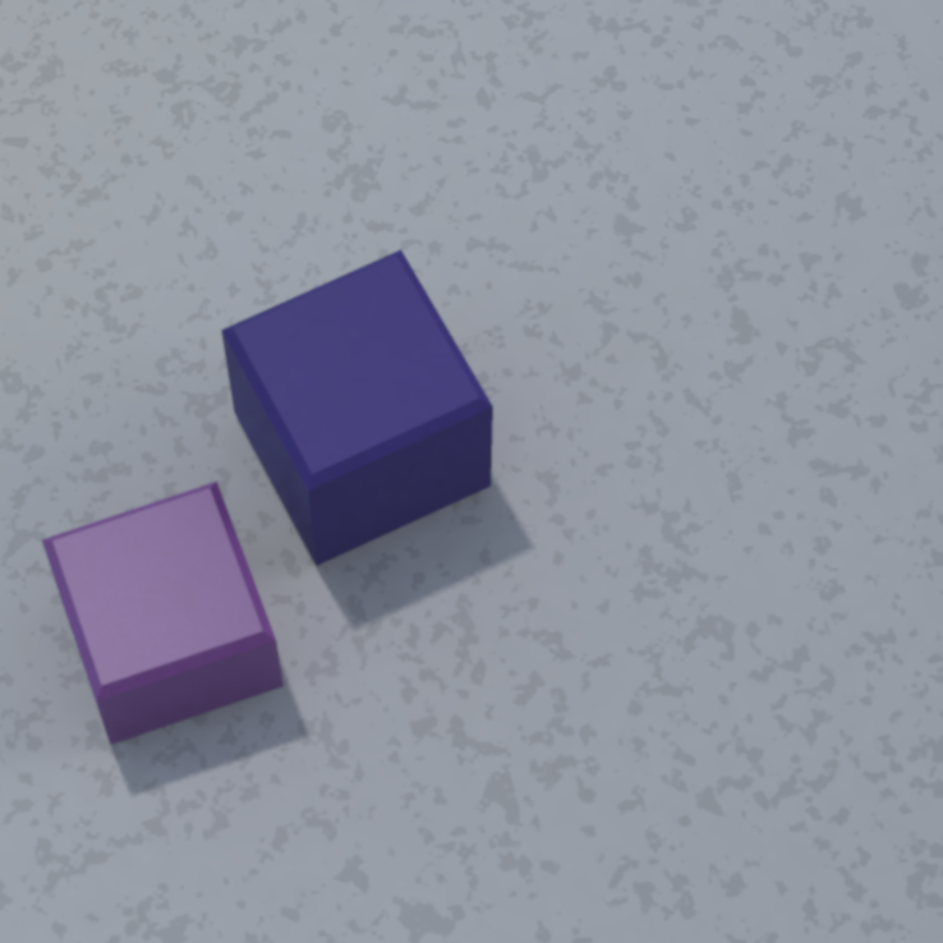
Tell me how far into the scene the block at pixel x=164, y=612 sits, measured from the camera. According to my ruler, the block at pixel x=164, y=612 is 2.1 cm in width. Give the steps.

Real size = 2.1 cm (given)
Opposite edges: (75, 642), (253, 582)
Size in pixels = √((253 - 75)² + (642 - 582)²) = 188 px
Focal length ≈ 2780 px
Distance = focal length · real size / size in pixels = 2780 · 2.1 / 188 = 31.1 cm
